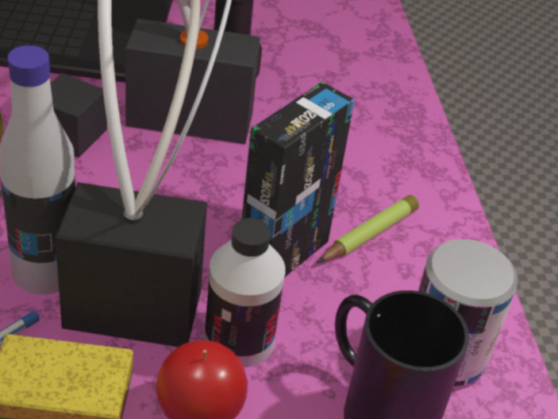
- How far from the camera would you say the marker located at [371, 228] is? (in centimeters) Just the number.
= 98.3
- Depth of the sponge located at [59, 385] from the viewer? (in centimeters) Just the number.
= 79.9
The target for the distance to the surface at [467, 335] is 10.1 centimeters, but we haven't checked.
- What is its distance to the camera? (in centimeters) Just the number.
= 76.7
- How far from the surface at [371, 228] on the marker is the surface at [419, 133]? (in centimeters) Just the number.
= 18.7
